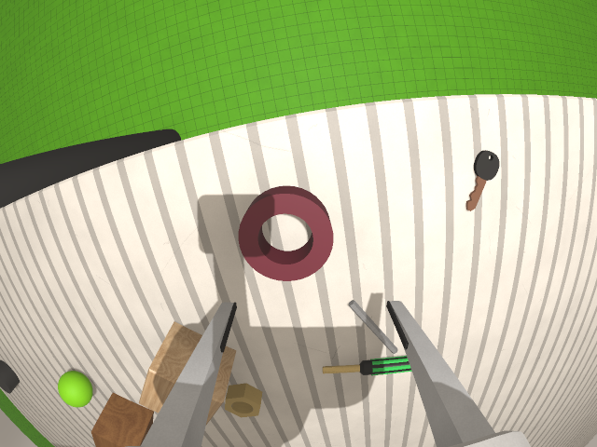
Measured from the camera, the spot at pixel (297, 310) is 21 centimetres away.
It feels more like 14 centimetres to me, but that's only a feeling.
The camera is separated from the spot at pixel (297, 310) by 21 centimetres.
